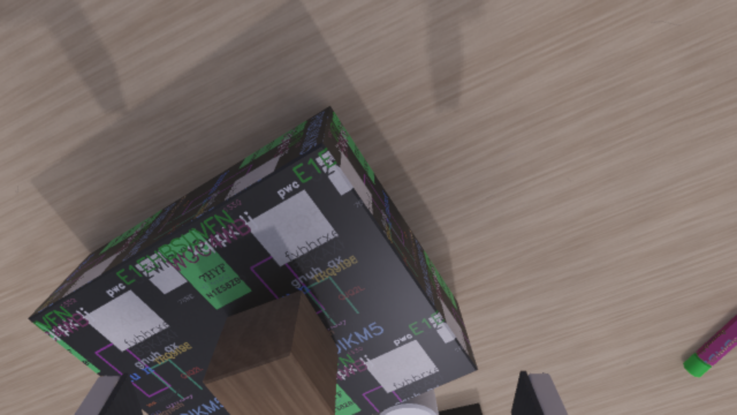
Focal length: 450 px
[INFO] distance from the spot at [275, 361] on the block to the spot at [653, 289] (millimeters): 172
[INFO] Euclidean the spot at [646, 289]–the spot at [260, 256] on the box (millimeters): 171
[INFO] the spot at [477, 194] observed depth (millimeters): 176
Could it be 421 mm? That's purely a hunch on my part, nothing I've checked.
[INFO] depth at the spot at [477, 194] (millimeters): 176
